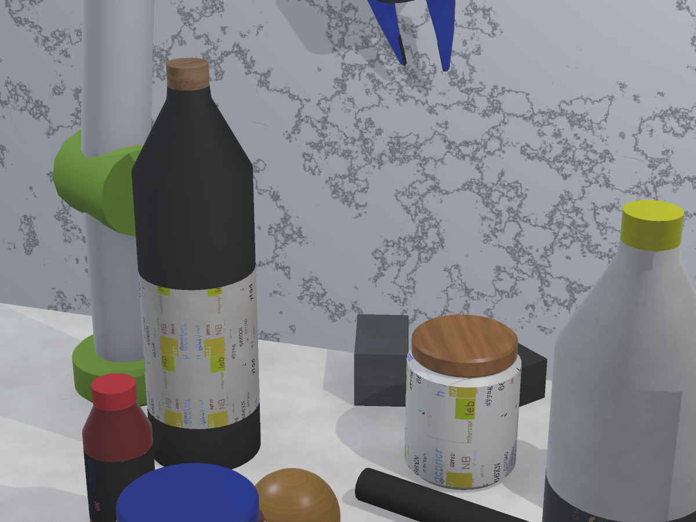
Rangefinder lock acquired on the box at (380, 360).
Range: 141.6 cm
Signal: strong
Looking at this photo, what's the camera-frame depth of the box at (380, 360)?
141.6 cm
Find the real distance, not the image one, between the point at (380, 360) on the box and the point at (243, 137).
around 50.8 cm
